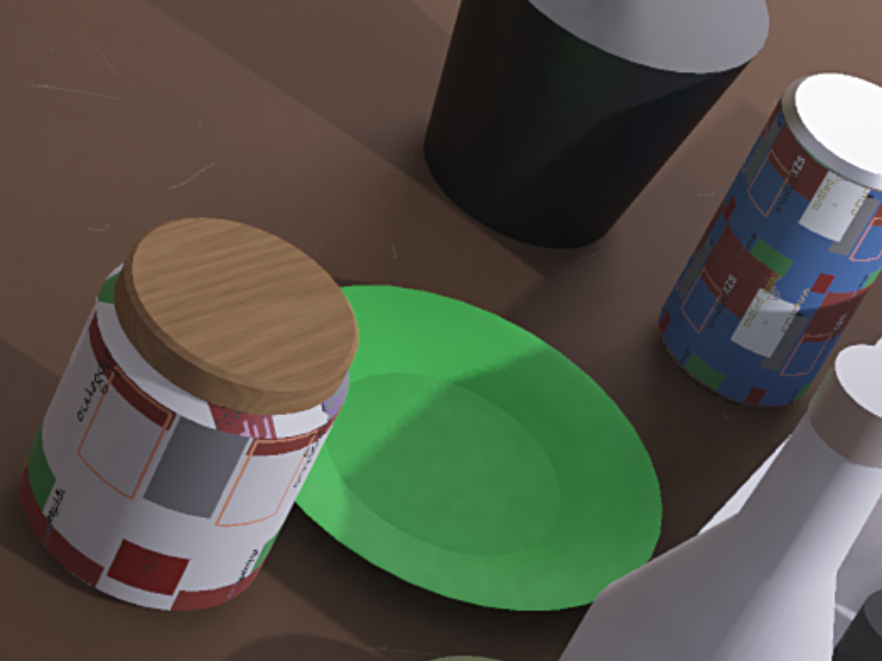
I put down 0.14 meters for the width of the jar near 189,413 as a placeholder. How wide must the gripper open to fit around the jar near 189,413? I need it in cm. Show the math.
Depth ≈ 131.5 cm
Edge pixels: (73, 356), (307, 473)
Span in the image = √((307 − 73)² + (473 − 356)²) = 262 px
Focal length ≈ 3970 px
Physical span = depth × span in the image ÷ focal length = 131.5 × 262 ÷ 3970 = 8.7 cm
